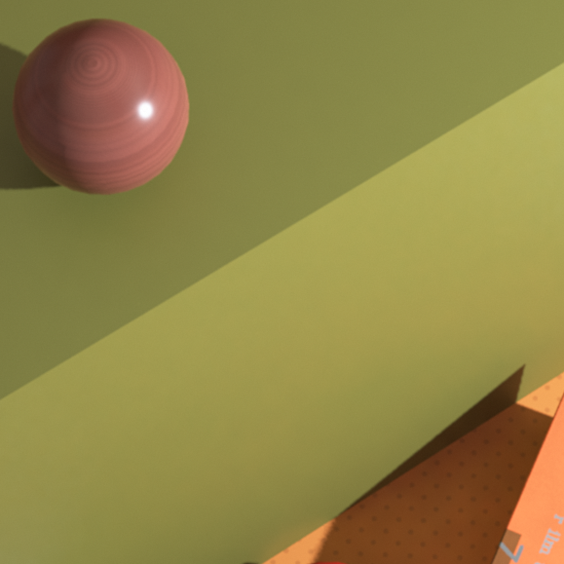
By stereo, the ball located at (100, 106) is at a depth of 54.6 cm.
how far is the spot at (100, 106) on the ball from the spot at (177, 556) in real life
26.1 cm

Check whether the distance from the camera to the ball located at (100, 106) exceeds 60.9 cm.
nope

